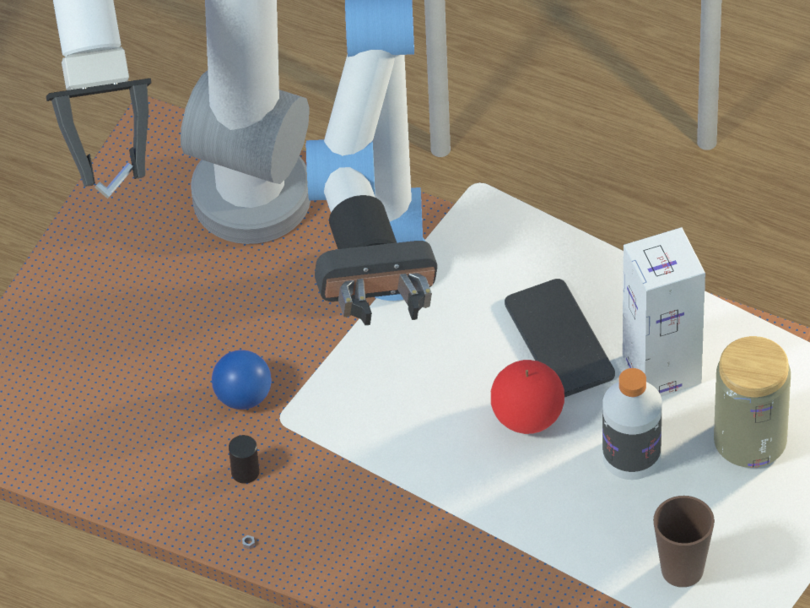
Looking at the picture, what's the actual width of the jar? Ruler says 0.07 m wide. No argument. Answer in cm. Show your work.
True size ~ 7.0 cm (from the question)
No estimate is needed, so the answer is 7.0 cm.
